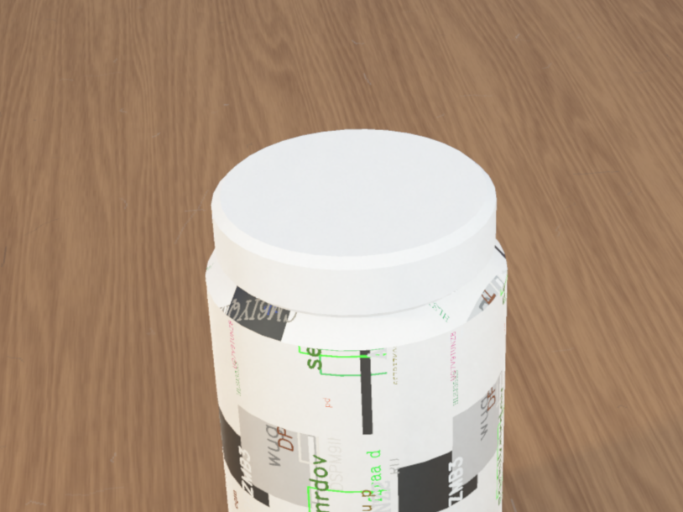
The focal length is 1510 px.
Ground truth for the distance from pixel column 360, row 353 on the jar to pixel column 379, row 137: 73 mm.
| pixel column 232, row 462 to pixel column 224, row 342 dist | 41 mm. |
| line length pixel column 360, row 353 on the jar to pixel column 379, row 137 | 73 mm. |
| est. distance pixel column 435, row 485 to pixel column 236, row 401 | 56 mm. |
